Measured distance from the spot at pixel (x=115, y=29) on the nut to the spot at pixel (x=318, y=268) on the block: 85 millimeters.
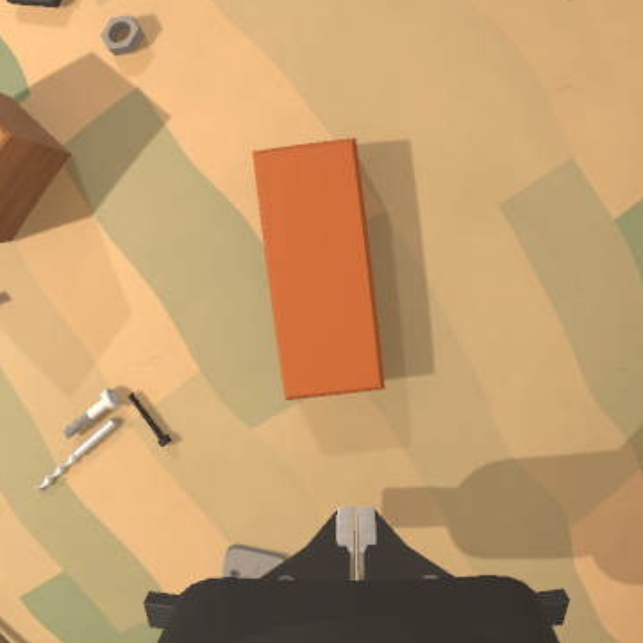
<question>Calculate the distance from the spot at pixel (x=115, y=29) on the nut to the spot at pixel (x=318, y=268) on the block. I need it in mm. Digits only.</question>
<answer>85</answer>
